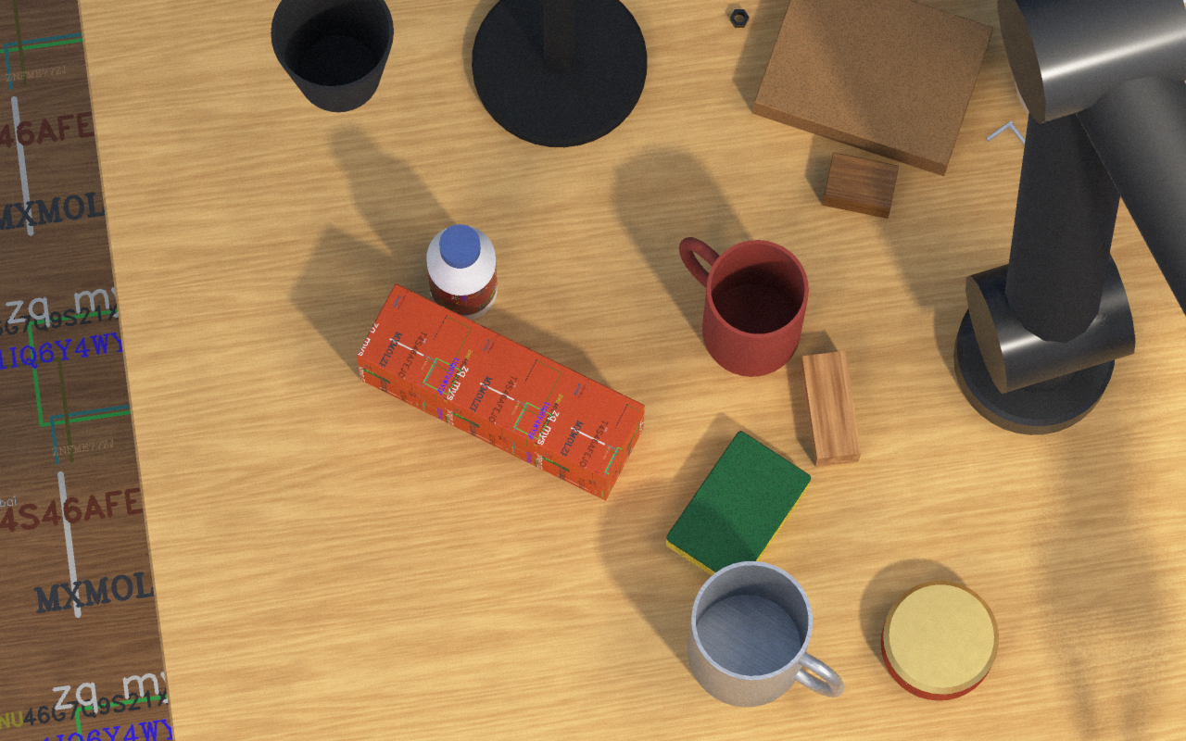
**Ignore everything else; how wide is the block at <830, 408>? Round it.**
4 cm

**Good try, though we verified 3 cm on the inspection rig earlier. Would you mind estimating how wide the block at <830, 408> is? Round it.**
3 cm

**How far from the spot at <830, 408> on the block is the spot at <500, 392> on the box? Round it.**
21 cm

